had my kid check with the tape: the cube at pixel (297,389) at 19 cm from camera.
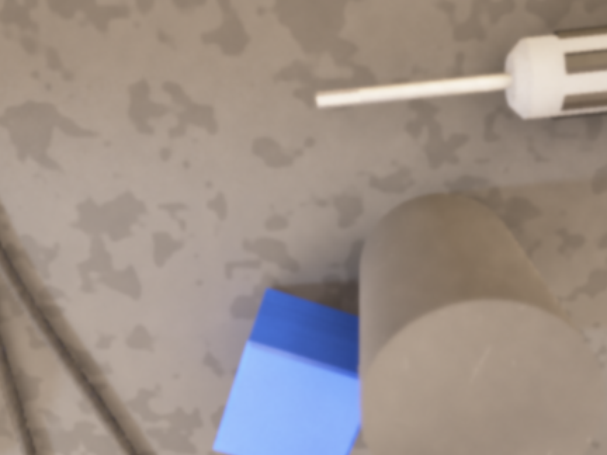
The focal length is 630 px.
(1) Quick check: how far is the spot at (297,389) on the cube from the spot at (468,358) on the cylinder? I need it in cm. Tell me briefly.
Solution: Straight line: 7.2 cm.
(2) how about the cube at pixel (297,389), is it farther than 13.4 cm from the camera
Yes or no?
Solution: Yes.
